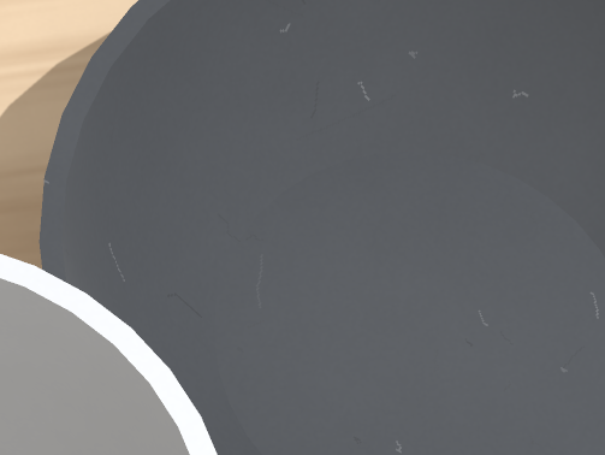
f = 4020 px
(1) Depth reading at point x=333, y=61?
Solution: The camera is separated from point x=333, y=61 by 57.4 cm.
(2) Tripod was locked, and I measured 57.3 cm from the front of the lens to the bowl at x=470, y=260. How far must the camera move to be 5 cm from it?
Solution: That would be 52.3 cm.
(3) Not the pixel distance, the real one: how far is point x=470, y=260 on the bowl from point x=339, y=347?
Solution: Measured point to point, point x=470, y=260 on the bowl and point x=339, y=347 are 2.4 cm apart.
